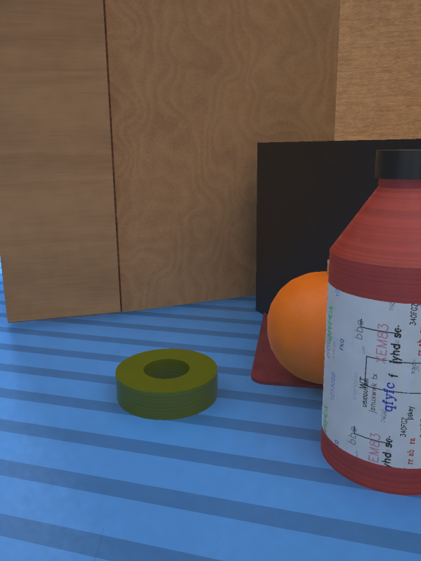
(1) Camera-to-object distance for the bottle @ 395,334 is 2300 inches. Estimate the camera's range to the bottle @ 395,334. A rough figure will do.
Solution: That 2300 inches doesn't fit this picture. I'd estimate 9 inches.
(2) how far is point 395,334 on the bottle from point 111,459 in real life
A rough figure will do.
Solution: About 7 inches apart.
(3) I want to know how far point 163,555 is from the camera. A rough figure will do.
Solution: Close to 9 inches.
